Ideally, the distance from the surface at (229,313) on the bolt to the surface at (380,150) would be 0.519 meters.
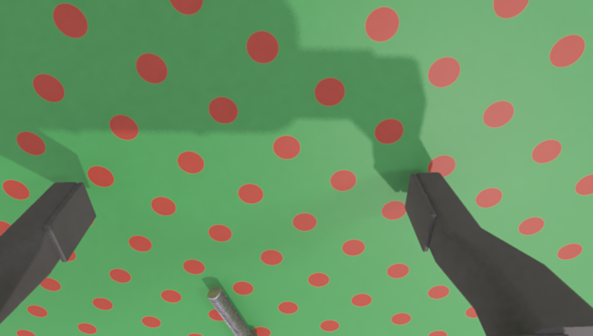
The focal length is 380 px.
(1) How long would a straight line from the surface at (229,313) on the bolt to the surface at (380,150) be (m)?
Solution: ~0.088 meters
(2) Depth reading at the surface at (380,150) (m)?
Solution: ~0.114 meters
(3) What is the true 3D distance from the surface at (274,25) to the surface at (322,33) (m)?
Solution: ~0.012 meters
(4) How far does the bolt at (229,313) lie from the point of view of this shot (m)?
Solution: ~0.149 meters
